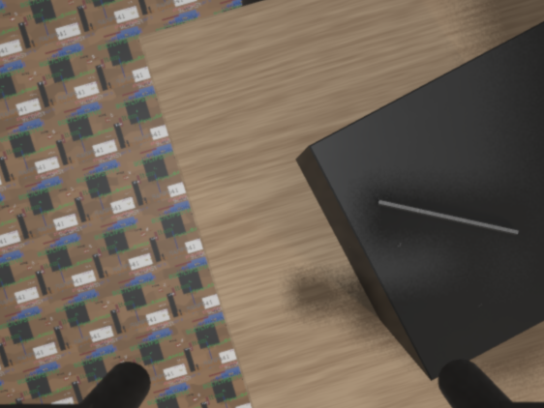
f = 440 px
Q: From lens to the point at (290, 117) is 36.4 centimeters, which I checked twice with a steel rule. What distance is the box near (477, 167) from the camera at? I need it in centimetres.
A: 24.6
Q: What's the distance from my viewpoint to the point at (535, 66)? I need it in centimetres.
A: 24.4
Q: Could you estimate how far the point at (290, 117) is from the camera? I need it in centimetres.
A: 36.4
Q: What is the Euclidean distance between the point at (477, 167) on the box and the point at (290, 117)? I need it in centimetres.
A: 16.4
